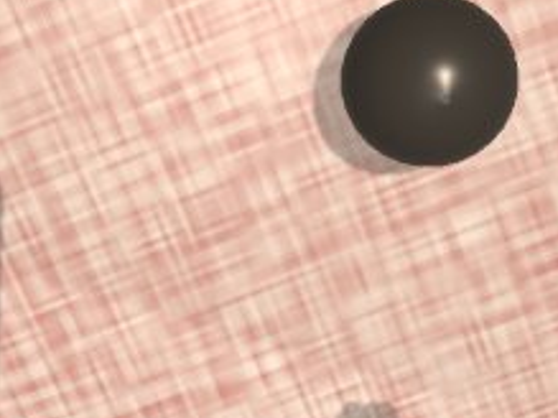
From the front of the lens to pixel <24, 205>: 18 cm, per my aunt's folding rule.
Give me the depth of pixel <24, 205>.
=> 18 cm
